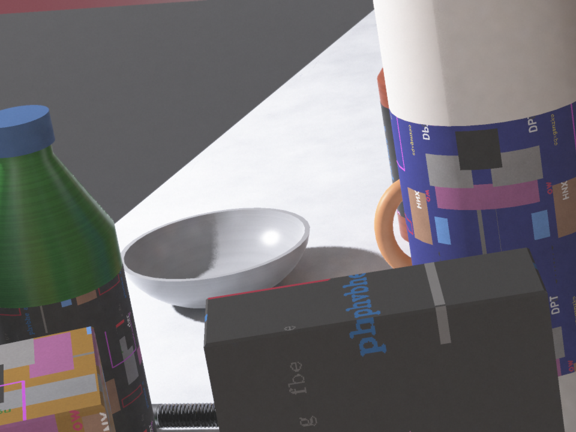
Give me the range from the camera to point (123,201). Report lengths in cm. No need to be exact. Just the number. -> 413
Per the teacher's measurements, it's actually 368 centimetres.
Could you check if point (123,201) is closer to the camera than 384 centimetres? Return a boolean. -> true
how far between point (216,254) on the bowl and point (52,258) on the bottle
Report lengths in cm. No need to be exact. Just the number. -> 29
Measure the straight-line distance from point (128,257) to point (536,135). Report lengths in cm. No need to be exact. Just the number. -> 32
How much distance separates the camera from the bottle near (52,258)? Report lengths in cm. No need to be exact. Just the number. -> 69
